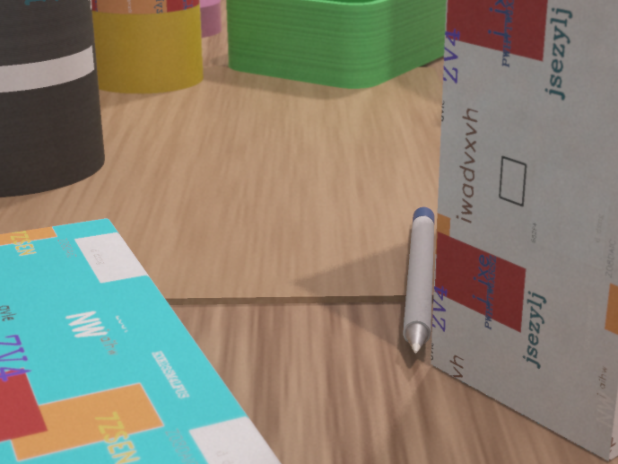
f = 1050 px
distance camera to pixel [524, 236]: 0.25 m
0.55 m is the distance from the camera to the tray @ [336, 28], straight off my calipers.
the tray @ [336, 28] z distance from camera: 0.55 m
